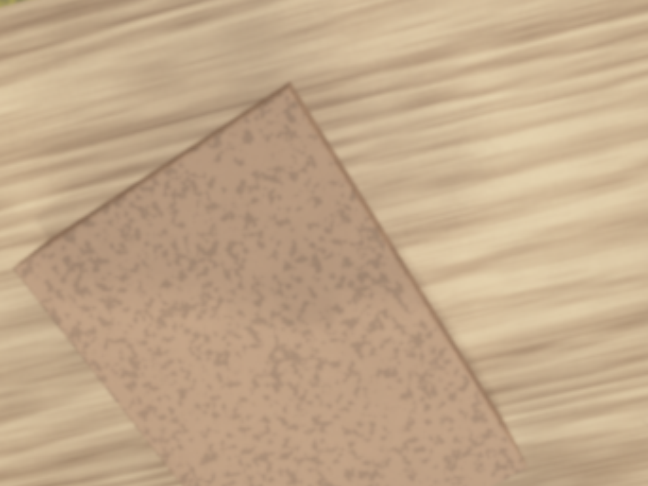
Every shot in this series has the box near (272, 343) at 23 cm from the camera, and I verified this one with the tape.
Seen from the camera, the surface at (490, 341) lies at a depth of 27 cm.
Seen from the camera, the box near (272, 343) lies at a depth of 23 cm.
